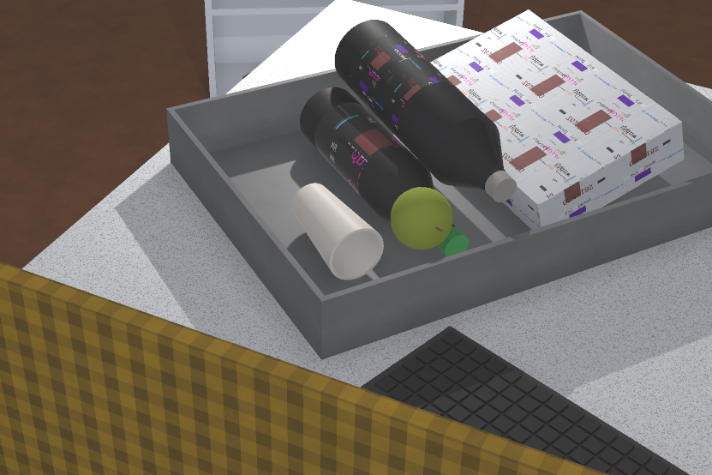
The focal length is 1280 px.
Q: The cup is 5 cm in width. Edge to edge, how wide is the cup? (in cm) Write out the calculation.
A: Physical size ≈ 5.0 cm (as stated)
There's nothing to calculate: the width is 5.0 cm.
